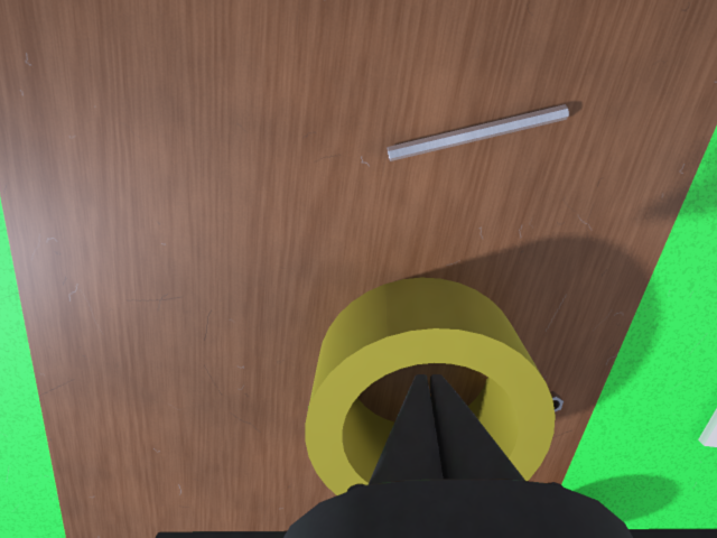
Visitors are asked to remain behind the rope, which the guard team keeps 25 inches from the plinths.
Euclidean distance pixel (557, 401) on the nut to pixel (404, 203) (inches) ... 5.6
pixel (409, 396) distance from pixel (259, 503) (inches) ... 7.8
